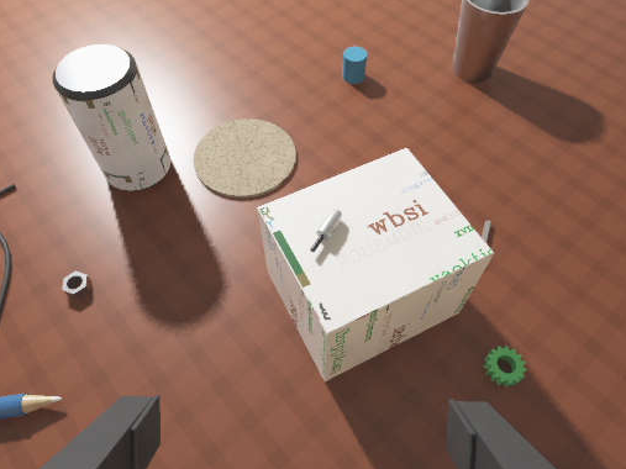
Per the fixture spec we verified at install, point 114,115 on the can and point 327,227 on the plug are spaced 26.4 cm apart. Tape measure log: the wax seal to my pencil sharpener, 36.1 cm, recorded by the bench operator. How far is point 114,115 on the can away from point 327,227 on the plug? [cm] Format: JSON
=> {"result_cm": 26.4}
